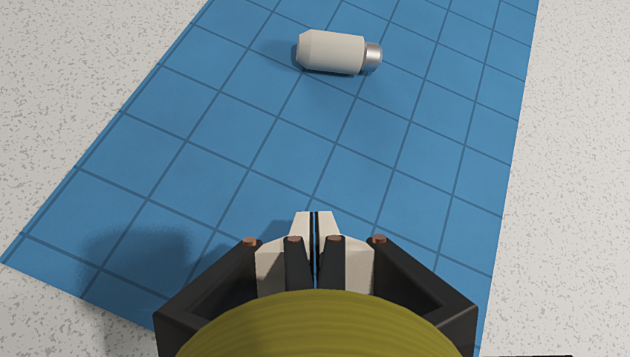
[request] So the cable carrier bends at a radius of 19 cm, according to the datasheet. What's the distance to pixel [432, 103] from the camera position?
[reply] around 25.2 cm
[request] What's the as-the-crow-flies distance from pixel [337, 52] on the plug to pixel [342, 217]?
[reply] around 10.2 cm
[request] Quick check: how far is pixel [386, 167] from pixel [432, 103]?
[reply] around 6.3 cm
